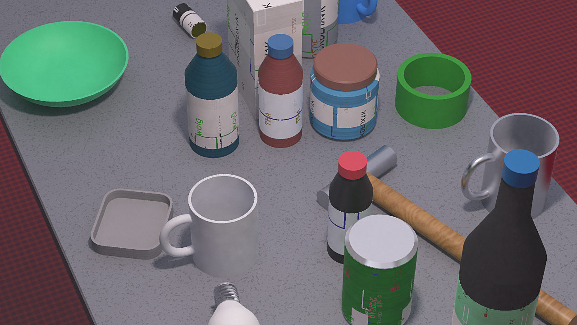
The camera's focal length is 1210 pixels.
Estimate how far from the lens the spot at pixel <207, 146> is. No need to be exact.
Around 145cm.
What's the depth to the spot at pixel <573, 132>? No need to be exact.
Roughly 254cm from the viewpoint.
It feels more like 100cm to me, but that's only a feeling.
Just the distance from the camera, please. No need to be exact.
The camera is 254cm from the spot at pixel <573, 132>.
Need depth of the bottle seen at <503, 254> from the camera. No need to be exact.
107cm or so.
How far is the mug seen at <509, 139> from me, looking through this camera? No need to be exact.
It's about 140cm away.
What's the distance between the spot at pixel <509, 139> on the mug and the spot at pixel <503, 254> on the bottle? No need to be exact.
It comes to 35cm.
